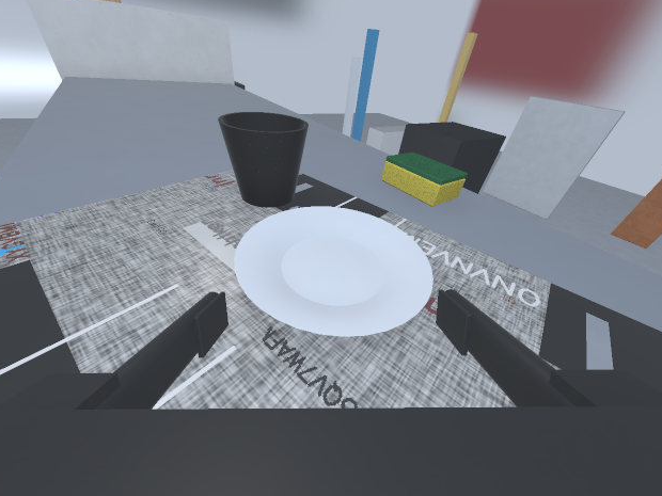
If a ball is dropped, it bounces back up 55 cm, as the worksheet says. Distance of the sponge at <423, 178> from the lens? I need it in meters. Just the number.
0.305
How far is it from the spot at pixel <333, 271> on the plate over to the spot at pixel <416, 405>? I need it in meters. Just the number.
0.098
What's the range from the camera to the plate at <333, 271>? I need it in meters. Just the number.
0.191
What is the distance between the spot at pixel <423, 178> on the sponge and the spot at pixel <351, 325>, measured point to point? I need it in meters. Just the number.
0.229
